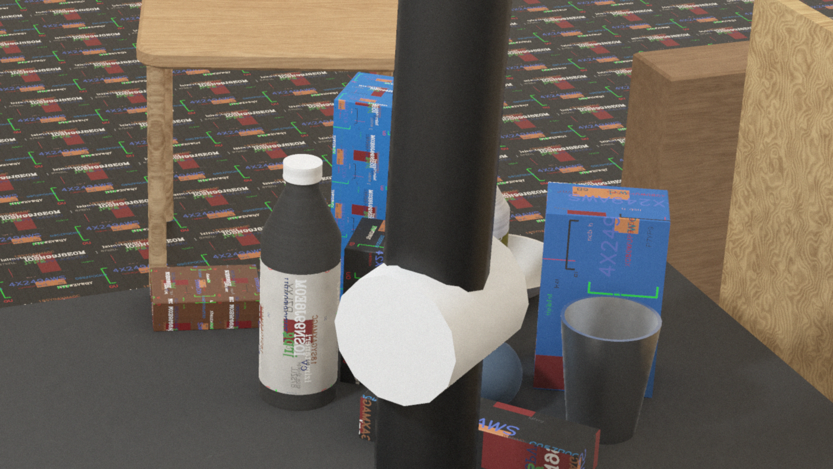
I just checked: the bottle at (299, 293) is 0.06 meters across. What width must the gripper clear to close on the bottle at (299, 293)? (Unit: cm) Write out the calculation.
True size ≈ 6.0 cm (from the question)
No estimate is needed, so the answer is 6.0 cm.
